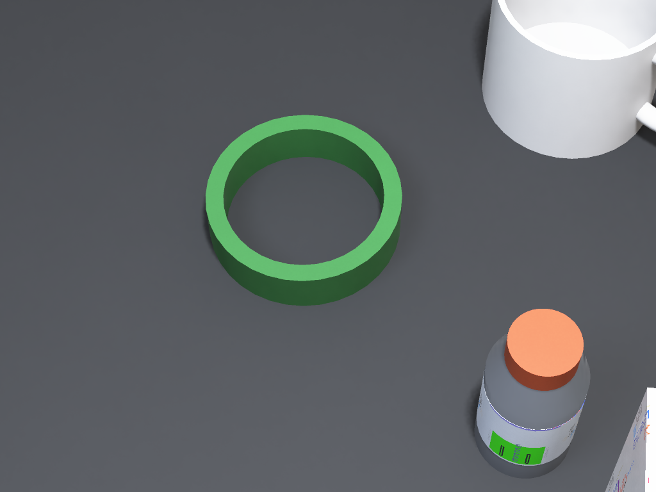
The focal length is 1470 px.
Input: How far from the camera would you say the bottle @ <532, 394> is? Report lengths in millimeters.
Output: 585 mm.
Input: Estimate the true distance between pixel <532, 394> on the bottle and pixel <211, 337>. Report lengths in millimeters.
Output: 168 mm.
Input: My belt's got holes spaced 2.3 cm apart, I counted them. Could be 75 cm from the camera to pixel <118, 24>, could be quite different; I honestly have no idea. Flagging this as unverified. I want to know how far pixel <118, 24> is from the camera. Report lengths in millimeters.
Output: 778 mm.
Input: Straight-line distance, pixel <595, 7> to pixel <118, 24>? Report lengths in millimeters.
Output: 249 mm.
